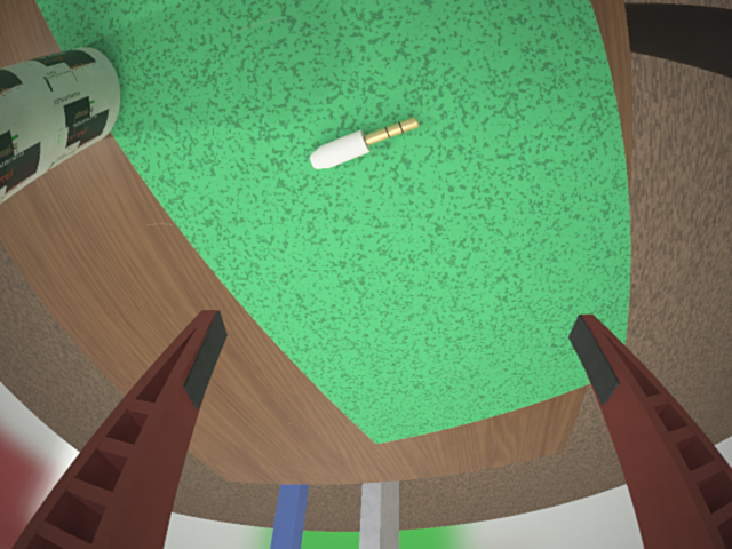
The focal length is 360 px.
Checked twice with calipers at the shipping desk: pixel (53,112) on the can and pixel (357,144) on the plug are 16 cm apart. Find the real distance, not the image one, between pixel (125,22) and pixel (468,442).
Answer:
50.6 cm
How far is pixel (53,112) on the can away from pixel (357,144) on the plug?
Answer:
16 cm
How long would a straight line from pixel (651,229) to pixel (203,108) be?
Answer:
150.7 cm
